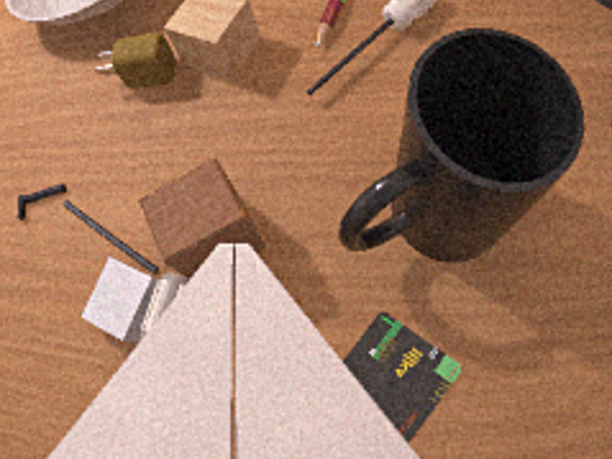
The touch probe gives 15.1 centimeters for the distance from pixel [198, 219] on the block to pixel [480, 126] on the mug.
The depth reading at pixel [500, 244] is 24.4 centimeters.
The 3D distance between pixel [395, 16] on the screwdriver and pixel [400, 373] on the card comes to 21.3 centimeters.
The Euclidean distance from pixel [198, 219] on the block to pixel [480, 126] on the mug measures 15.1 centimeters.
